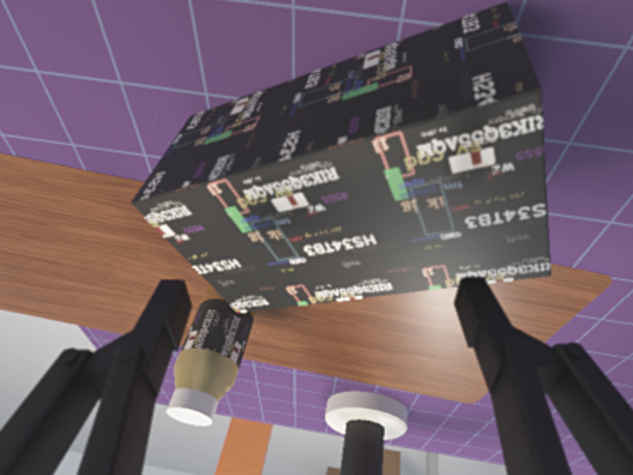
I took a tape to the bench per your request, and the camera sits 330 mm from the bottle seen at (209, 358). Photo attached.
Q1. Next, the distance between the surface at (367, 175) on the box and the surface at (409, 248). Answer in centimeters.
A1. 4.6

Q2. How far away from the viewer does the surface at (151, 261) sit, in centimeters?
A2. 37.4

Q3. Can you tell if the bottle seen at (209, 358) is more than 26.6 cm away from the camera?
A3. yes

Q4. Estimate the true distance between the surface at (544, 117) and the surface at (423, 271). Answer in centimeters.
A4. 10.6

